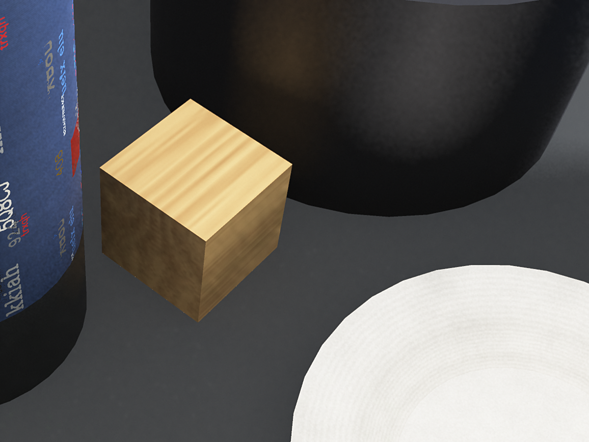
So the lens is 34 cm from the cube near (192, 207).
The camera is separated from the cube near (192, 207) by 34 cm.
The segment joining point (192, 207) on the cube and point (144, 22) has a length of 16 cm.
